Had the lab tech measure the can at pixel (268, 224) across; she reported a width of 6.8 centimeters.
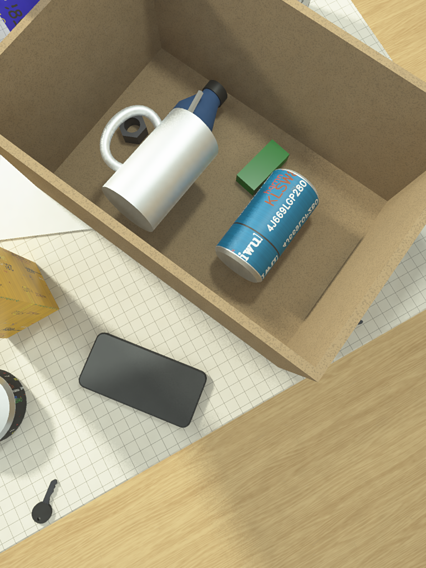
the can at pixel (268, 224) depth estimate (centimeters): 43.8
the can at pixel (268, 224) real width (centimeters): 6.8
